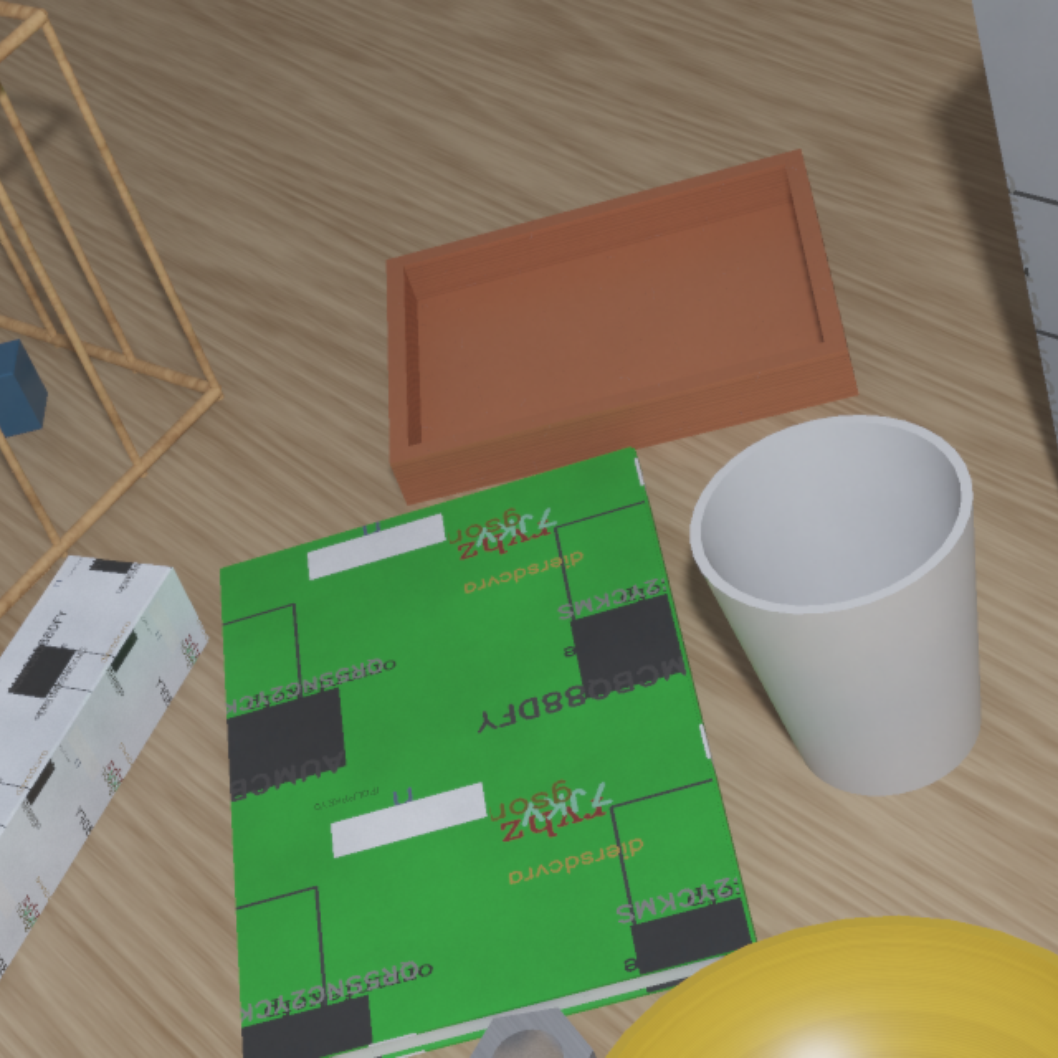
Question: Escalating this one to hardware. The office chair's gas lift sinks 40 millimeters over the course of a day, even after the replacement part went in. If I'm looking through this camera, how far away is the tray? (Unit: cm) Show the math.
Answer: True size ≈ 15.9 cm
Edges: (388, 380), (828, 272)
Apparent size = √((828 − 388)² + (380 − 272)²) = 453 px
Focal length ≈ 2580 px
Depth = focal length × true size / apparent size = 2580 × 15.9 / 453 = 90.6 cm
